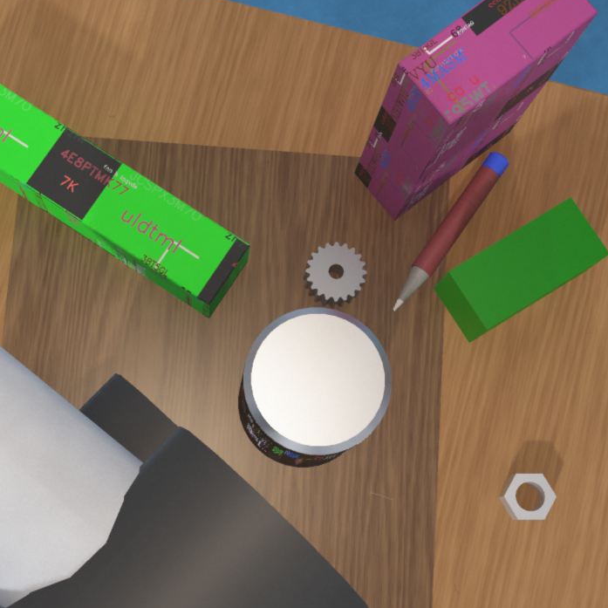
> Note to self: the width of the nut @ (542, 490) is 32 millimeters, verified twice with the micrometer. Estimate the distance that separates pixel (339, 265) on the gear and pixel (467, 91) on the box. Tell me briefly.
I get 168 millimeters.
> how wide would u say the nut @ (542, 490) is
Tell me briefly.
You said it's 32 millimeters.
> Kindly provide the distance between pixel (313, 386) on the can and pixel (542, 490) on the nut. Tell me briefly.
It comes to 176 millimeters.
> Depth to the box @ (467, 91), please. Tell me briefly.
574 millimeters.
